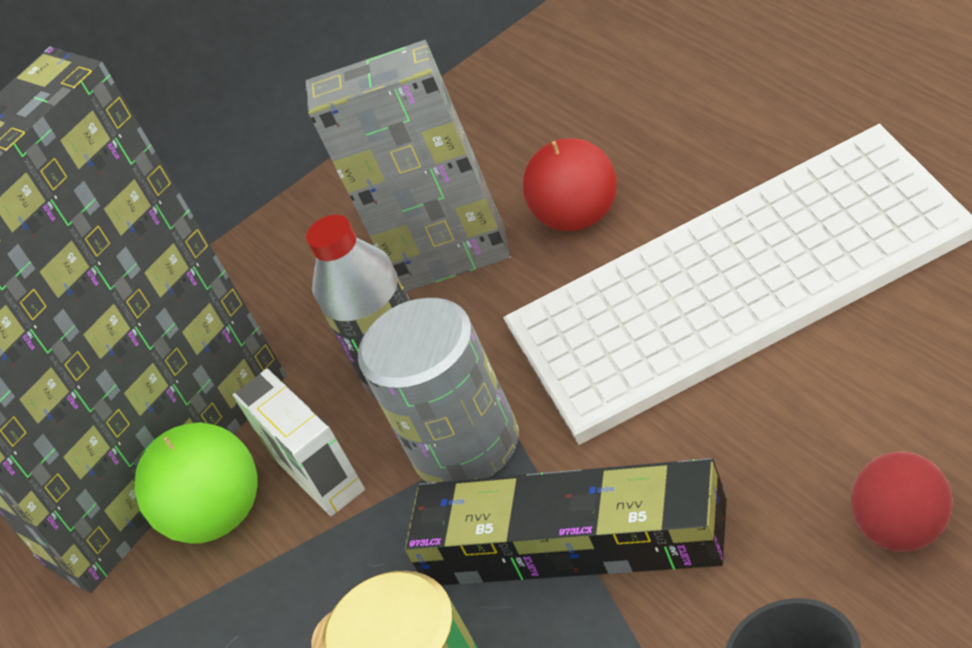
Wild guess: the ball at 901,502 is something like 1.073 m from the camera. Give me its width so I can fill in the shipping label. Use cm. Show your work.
Depth ≈ 97.9 cm
Endpoints: (851, 501), (951, 501)
Size in pixels = 951 - 851 = 100 px
Focal length ≈ 1750 px
True size = depth · size in pixels / focal length = 97.9 · 100 / 1750 = 5.6 cm
